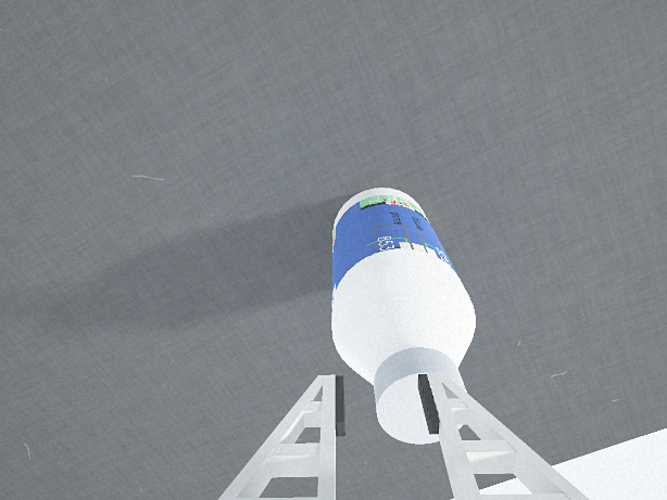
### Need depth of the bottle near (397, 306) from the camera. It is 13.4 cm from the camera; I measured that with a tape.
The camera is 13.4 cm from the bottle near (397, 306).

